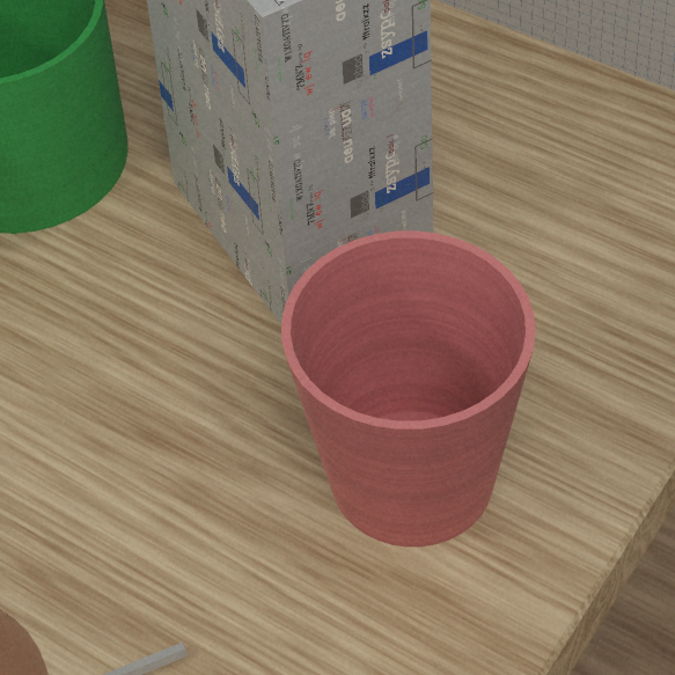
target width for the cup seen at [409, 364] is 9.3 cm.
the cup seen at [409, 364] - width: 7.3 cm
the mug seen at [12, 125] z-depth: 72.3 cm
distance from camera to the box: 61.5 cm
